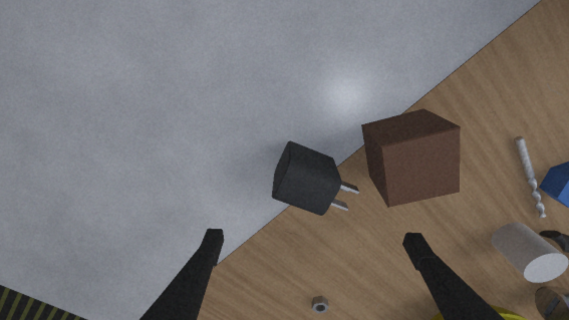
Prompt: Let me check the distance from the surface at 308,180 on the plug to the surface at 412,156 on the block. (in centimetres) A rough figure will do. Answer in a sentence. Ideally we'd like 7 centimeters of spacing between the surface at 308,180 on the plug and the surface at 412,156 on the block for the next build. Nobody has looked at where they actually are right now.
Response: I'd say 5 centimeters.

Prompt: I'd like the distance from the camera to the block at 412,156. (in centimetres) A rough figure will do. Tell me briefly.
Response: Roughly 12 centimeters.

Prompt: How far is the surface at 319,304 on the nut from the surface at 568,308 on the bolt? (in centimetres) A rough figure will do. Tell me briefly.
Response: 18 centimeters or so.

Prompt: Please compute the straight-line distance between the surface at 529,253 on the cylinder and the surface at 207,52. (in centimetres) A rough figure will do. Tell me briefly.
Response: Around 23 centimeters.

